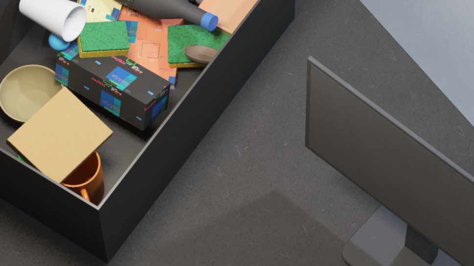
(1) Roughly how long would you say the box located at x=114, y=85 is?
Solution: 0.21 m.
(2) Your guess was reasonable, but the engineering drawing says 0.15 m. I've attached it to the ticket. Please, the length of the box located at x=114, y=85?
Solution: 0.15 m.
